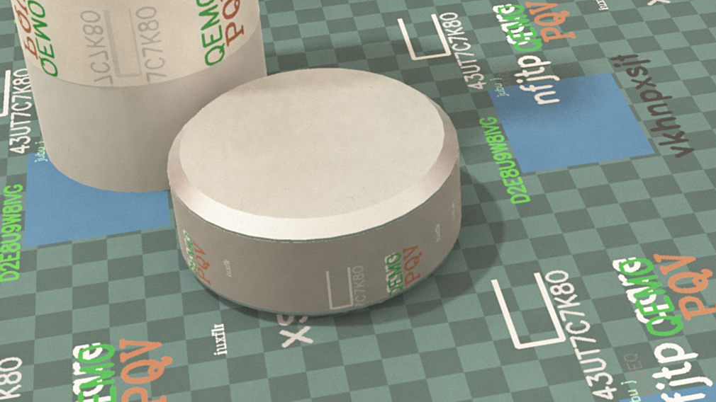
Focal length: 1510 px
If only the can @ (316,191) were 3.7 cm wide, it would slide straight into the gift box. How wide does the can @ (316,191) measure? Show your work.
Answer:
Depth: about 43.2 cm
Opposite edges: (175, 215), (459, 168)
Size in the image = sqrt((459 - 175)^2 + (215 - 168)^2) = 288 px
True size = depth * size in the image / focal length = 43.2 * 288 / 1510 = 8.2 cm
